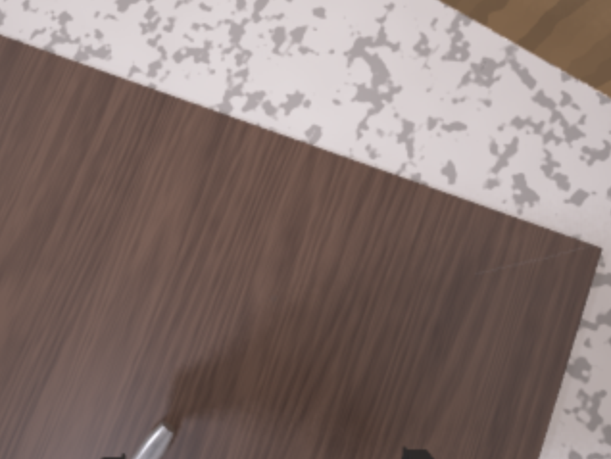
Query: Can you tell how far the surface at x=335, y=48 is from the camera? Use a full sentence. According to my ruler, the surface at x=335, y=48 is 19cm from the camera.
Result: In camera coordinates, the surface at x=335, y=48 has a depth of 19cm.
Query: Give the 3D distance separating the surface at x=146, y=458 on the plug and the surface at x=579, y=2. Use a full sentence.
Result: Measured in 3D, the distance from the surface at x=146, y=458 on the plug to the surface at x=579, y=2 is 61cm.
